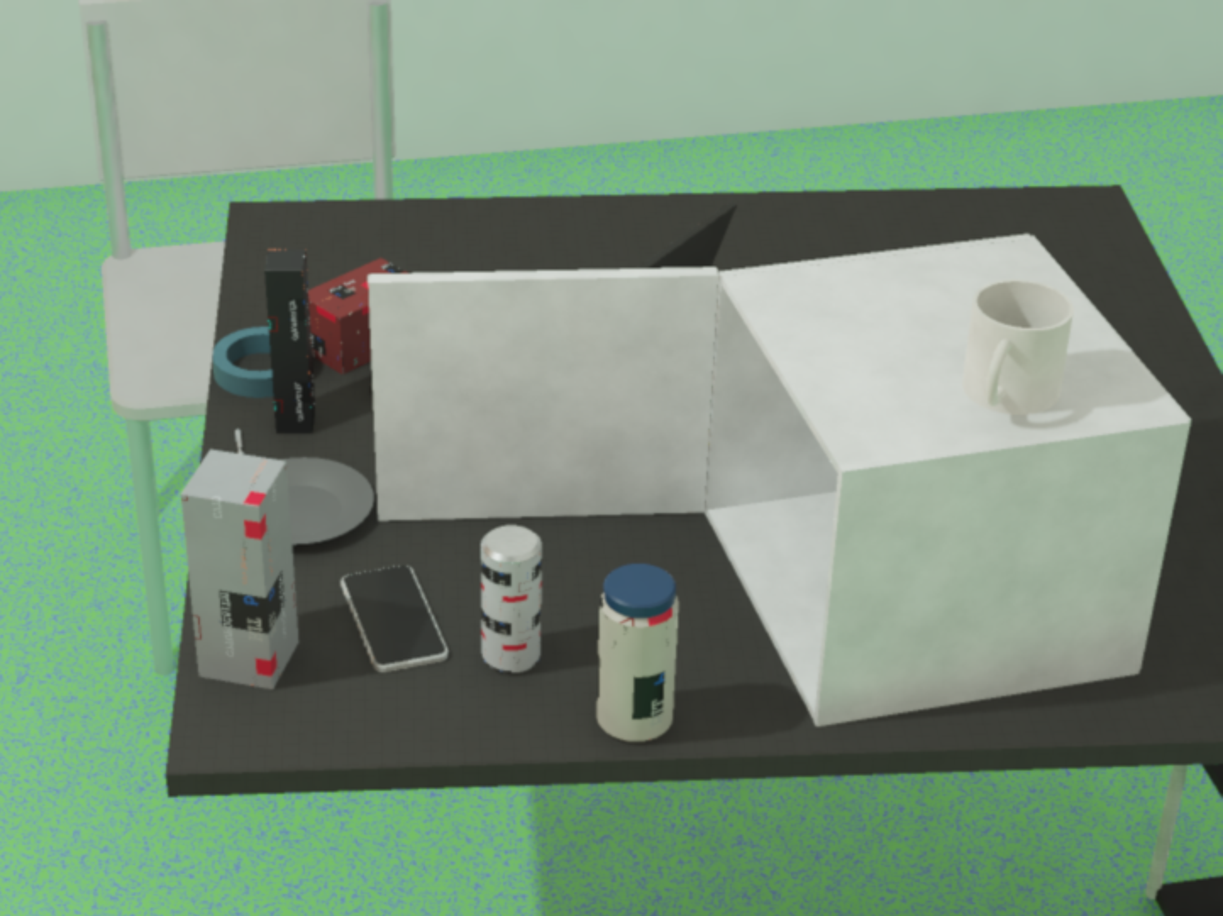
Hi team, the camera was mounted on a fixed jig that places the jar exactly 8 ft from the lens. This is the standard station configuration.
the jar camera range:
8 ft
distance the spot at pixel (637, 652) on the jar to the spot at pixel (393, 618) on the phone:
1 ft
